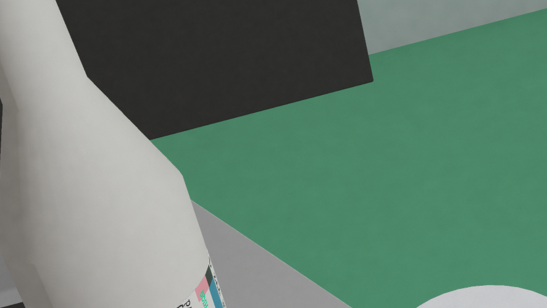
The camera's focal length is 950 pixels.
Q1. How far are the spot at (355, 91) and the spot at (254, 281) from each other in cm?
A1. 215.1 cm.

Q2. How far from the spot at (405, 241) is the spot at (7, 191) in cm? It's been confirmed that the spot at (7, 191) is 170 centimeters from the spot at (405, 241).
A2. 170 cm.

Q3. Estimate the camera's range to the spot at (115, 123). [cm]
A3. 35.4 cm.

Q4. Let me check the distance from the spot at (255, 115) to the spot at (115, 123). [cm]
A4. 241.2 cm.

